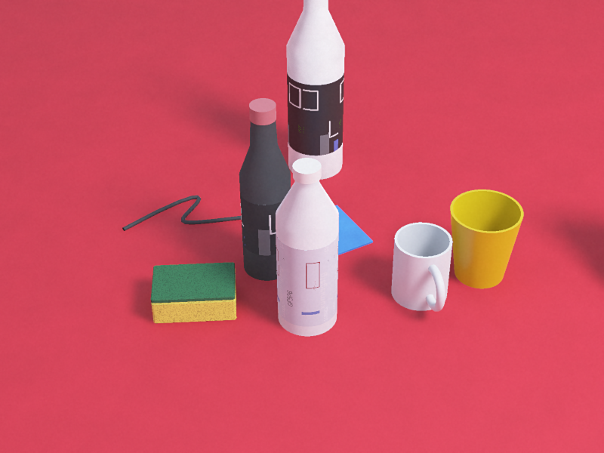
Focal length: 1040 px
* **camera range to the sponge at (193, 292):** 120 cm.
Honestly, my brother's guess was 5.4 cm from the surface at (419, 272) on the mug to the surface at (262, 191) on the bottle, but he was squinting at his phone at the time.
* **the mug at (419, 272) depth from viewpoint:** 119.4 cm.
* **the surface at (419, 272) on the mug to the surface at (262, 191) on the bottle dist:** 20.3 cm.
